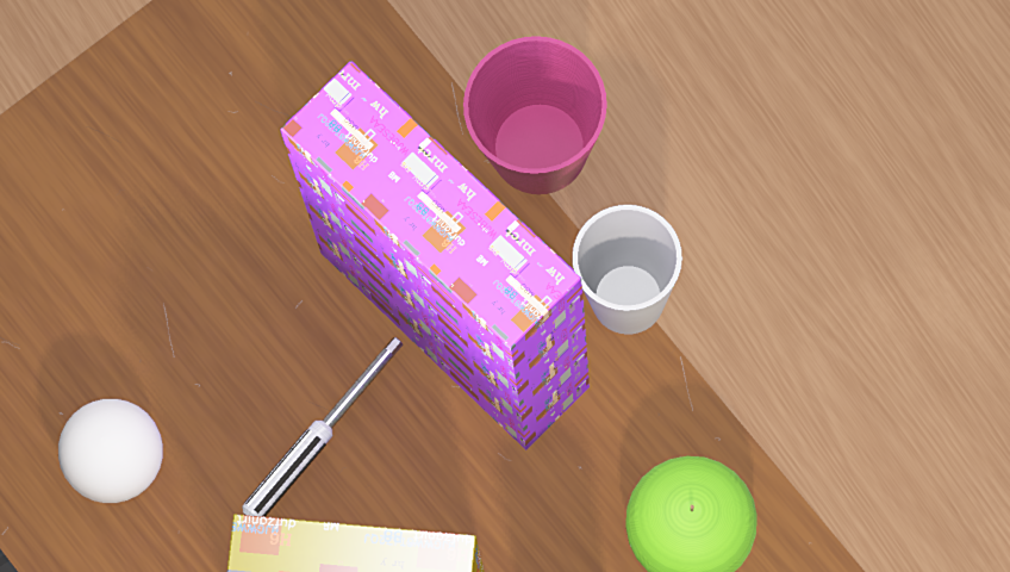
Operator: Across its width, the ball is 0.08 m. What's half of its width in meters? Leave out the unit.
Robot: 0.04
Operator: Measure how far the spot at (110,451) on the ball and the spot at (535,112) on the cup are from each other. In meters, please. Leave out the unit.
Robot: 0.44
